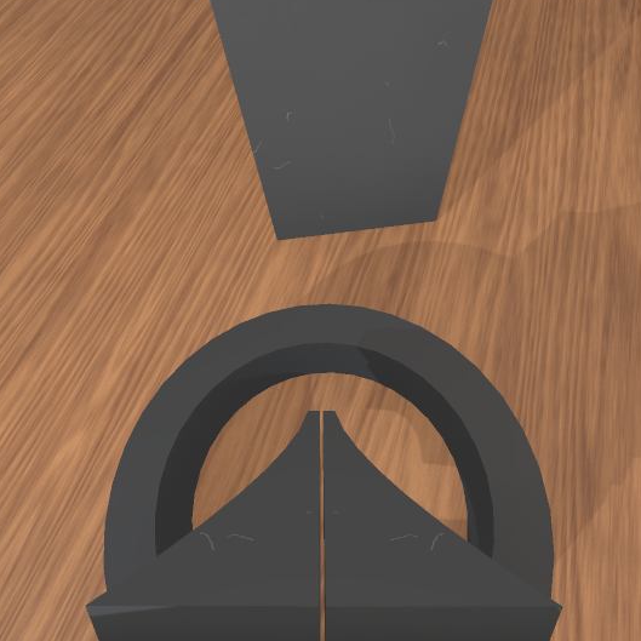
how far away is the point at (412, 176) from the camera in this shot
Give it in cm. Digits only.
13.3
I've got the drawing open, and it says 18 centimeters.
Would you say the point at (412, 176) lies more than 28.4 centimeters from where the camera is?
Nope.
